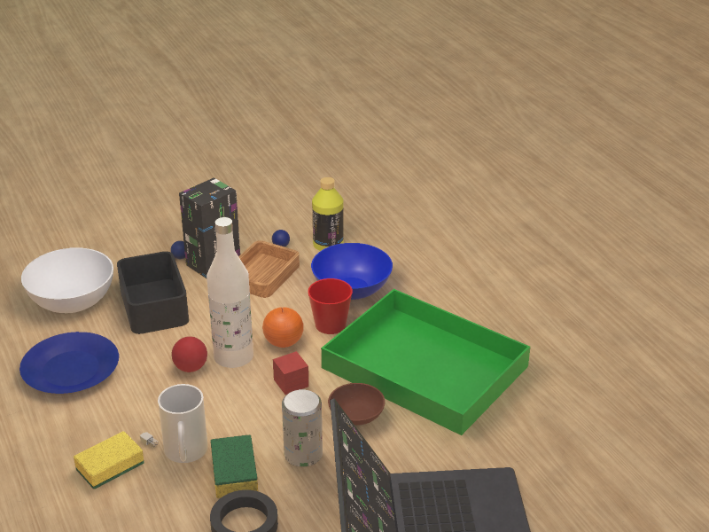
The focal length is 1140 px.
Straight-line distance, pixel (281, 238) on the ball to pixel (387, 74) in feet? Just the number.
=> 3.1
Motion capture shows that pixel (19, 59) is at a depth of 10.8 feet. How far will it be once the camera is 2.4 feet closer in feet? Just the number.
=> 8.4
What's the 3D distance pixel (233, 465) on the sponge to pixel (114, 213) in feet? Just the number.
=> 3
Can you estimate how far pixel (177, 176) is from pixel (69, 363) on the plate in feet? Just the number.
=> 2.4
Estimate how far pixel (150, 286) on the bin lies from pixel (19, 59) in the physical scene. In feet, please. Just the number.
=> 4.1
